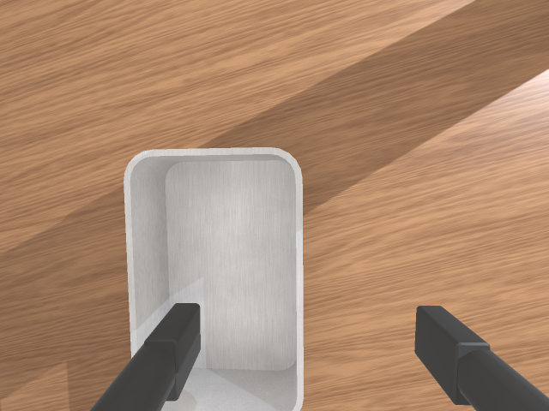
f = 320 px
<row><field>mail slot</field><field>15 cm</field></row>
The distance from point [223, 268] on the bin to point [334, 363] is 10 cm.
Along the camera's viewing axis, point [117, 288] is 24 cm out.
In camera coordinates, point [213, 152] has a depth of 17 cm.
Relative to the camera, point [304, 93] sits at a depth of 22 cm.
